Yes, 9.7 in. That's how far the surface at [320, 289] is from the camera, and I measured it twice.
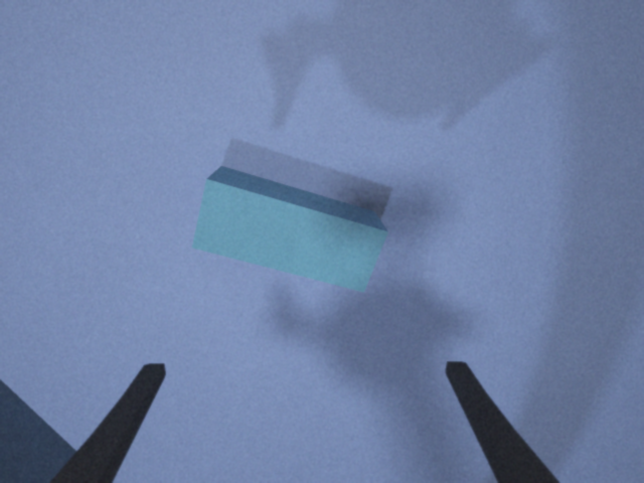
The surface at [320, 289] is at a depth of 9.7 in.
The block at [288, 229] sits 7.5 in from the camera.
